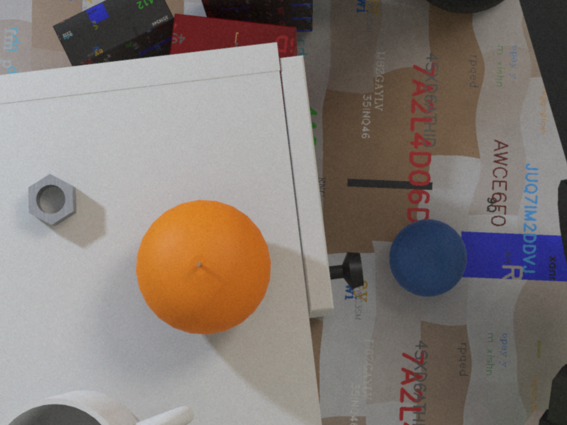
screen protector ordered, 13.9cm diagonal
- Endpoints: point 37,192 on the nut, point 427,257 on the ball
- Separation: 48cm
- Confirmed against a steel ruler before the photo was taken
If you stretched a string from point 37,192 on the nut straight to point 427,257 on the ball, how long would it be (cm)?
48cm
